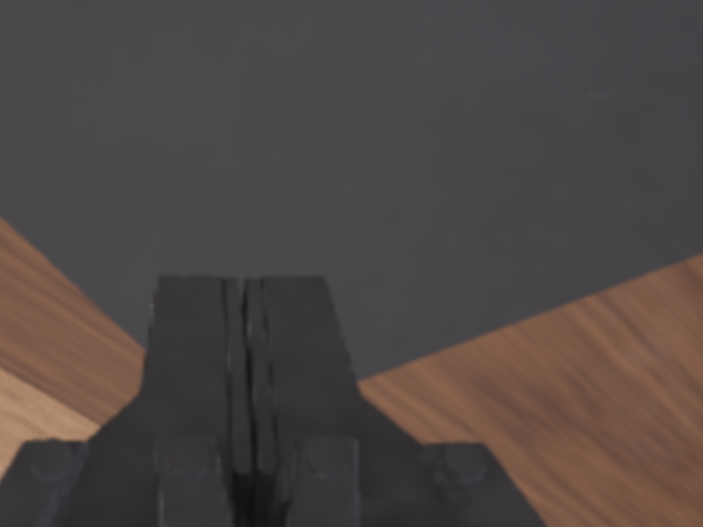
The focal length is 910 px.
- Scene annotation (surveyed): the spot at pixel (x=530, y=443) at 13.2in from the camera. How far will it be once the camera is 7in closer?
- 6.2in
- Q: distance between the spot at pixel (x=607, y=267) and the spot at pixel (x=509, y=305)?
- 1.1in
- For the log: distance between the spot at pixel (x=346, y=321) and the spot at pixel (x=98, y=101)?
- 4.1in
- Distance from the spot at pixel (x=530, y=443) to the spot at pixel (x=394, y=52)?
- 6.8in
